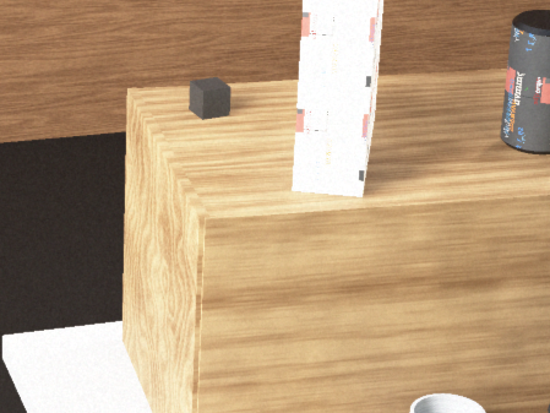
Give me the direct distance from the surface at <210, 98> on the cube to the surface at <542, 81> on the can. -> 0.31 m
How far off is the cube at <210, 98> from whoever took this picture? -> Estimated at 1.81 m.
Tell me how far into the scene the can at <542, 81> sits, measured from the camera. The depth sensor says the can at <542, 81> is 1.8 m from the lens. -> 1.8 m, as you mentioned.
